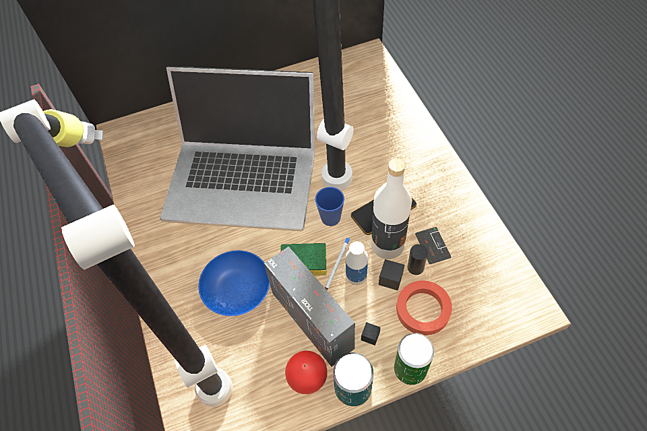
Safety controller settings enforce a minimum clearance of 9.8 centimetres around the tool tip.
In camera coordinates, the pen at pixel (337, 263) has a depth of 123.9 centimetres.
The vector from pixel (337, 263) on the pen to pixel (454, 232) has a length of 28.3 centimetres.
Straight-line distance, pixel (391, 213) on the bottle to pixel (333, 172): 27 centimetres.
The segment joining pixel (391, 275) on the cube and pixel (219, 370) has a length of 40.3 centimetres.
